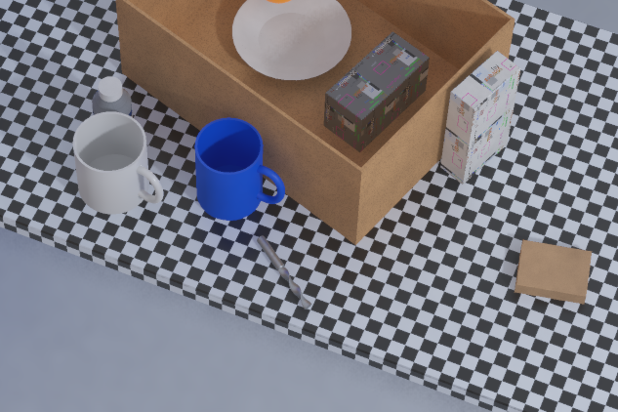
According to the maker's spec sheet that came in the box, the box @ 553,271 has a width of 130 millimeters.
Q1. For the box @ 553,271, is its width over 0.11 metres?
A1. Yes.

